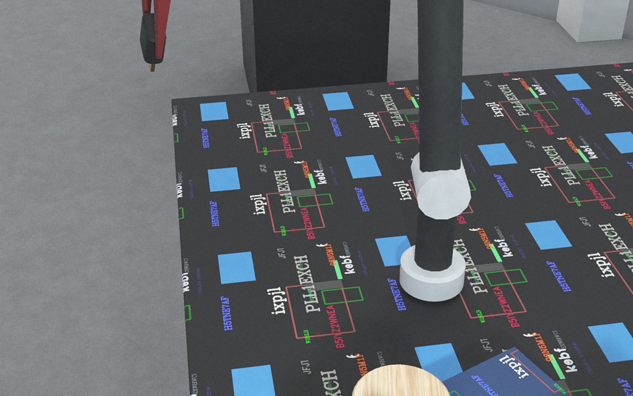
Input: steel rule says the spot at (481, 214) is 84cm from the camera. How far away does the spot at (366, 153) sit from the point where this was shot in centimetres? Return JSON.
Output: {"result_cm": 93}
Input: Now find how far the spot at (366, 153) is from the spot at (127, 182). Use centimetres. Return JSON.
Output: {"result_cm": 125.7}
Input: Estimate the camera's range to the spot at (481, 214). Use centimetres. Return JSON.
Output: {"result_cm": 84}
